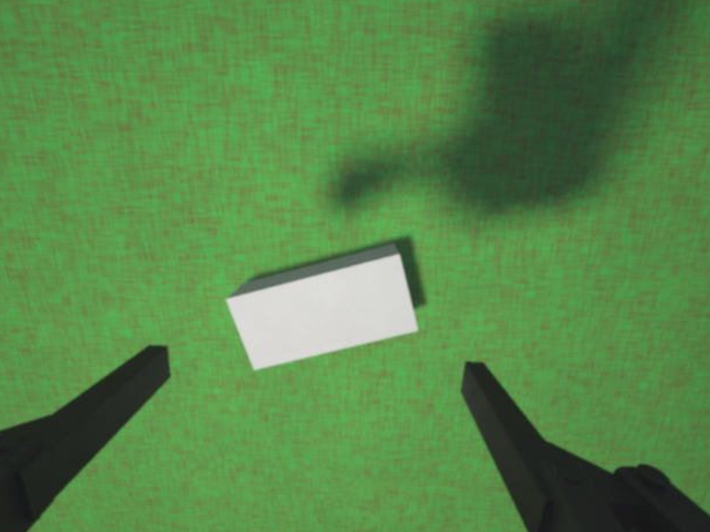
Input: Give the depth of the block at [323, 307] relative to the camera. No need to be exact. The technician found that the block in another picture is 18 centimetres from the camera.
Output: It's 22 centimetres away.
